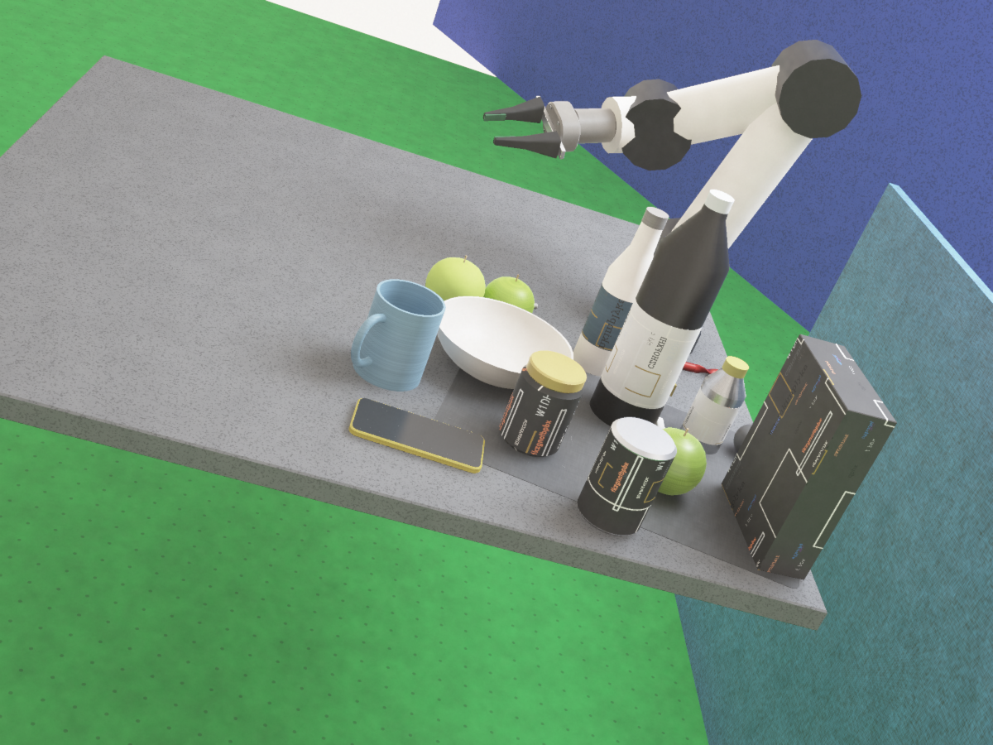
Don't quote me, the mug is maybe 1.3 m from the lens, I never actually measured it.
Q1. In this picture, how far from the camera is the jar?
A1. The jar is at a depth of 1.32 m.

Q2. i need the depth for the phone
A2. Seen from the camera, the phone lies at a depth of 1.3 m.

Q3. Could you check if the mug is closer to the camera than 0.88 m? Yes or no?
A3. no

